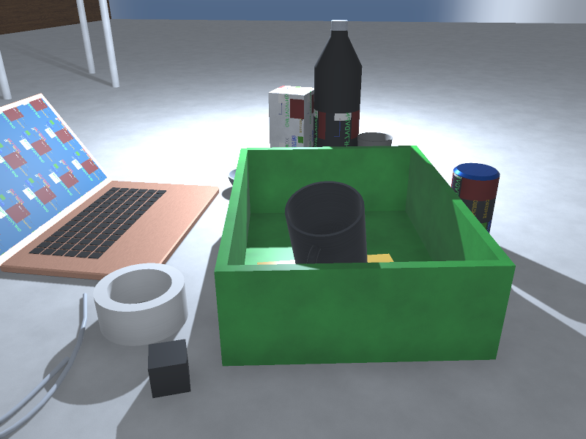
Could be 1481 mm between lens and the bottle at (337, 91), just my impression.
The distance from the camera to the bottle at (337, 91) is 910 mm.
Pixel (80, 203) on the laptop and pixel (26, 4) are 4017 mm apart.
